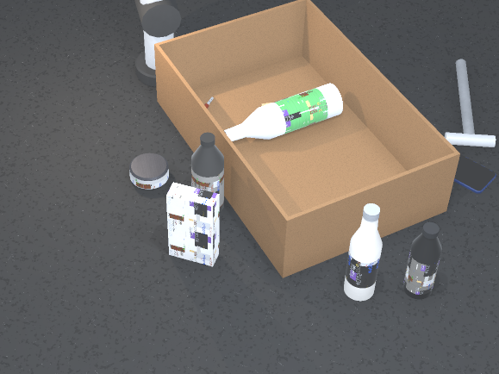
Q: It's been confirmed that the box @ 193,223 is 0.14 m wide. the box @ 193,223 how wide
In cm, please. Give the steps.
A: Actual size = 14.0 cm (your figure)
So the width is 14.0 cm.
